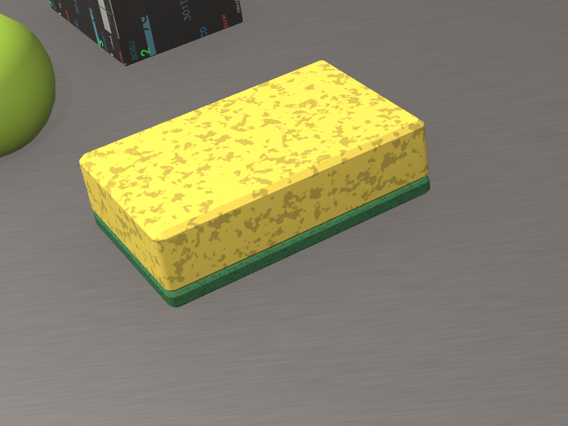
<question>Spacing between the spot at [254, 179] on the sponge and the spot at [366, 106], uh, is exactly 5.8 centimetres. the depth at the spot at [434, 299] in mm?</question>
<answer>It's 388 millimetres away.</answer>
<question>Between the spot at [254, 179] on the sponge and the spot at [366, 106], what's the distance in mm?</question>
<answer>The stated value is 58 millimetres.</answer>
